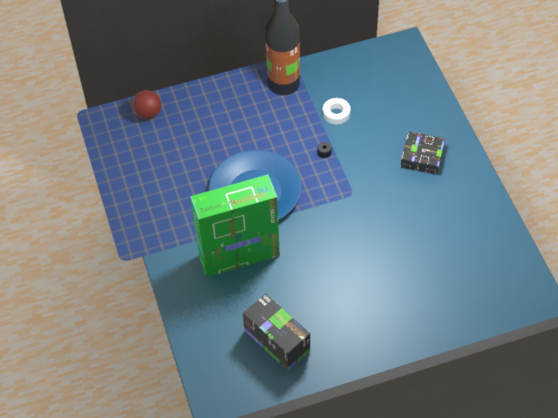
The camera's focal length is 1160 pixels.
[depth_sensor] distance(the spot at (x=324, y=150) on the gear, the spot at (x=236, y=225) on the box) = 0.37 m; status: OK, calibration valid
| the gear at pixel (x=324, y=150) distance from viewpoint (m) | 2.58 |
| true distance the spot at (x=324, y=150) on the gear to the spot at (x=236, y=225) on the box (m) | 0.37 |
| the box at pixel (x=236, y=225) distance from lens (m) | 2.3 |
